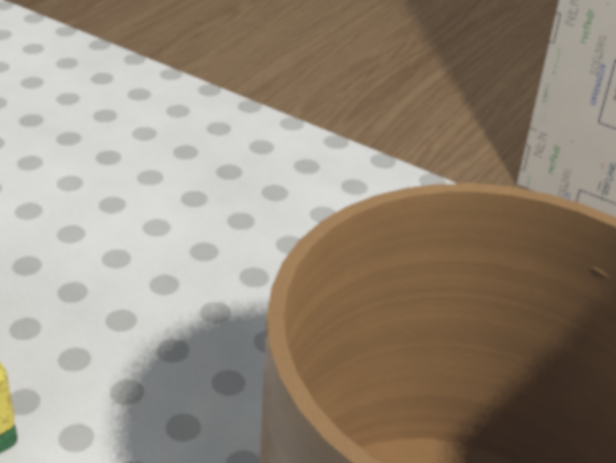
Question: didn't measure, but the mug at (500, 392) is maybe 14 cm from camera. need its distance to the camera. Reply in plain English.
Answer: The camera is 24.6 cm from the mug at (500, 392).

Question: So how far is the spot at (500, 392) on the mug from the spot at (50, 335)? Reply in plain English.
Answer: Roughly 12.4 cm.

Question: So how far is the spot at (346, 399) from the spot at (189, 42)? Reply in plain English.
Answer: About 200.1 cm, straight-line.

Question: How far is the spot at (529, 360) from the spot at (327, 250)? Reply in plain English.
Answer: Roughly 6.3 cm.

